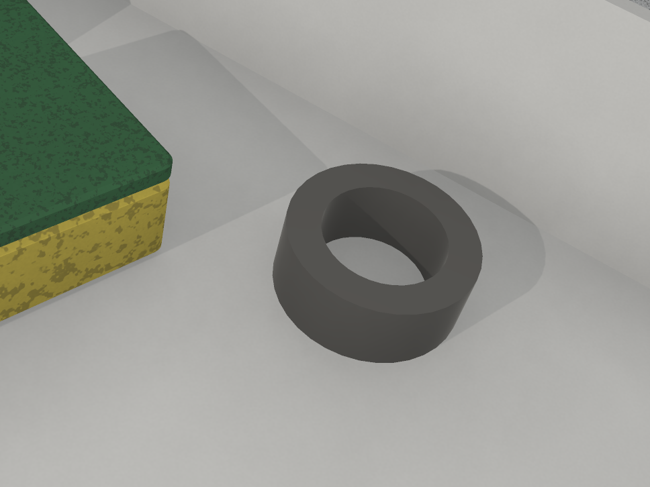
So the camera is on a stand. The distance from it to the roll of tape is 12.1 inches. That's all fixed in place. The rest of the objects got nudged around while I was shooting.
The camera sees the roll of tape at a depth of 12.1 inches.
